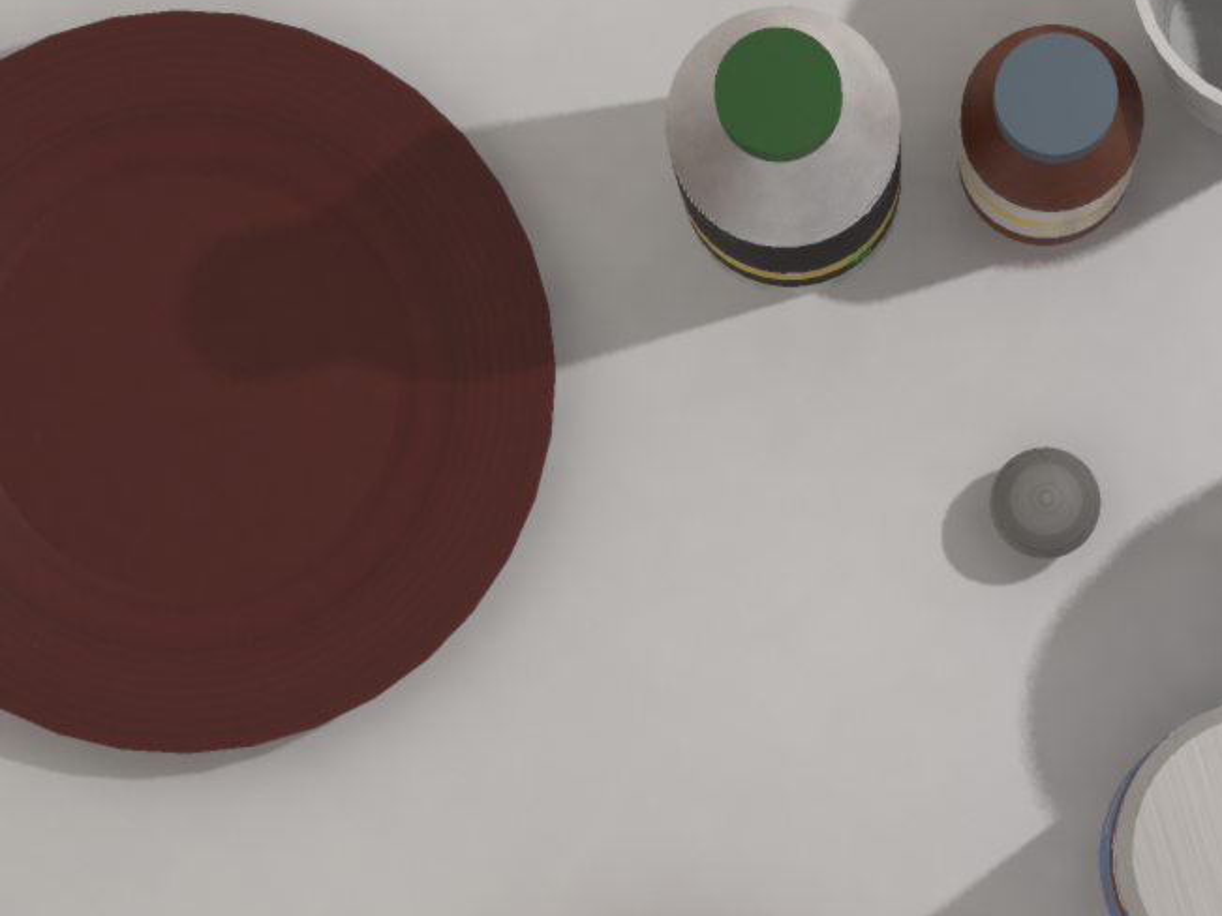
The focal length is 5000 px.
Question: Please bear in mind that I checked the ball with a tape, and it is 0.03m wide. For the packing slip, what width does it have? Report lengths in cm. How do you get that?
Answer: Real size ≈ 3.0 cm (your figure)
Answer: 3.0 cm
